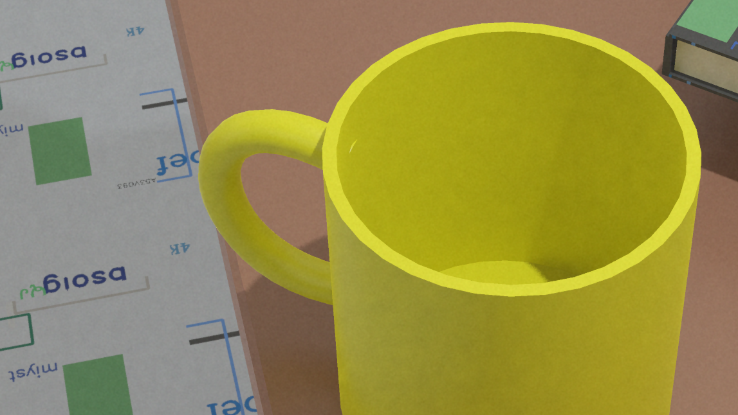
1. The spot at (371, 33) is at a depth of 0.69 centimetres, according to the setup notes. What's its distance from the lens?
About 56.4 centimetres, going by the photo. Is 0.69 centimetres a typo?
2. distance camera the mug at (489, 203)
It's about 48.5 centimetres away.
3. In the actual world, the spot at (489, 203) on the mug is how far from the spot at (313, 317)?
Roughly 5.3 centimetres.
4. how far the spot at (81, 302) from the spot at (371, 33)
Approximately 109.6 centimetres.
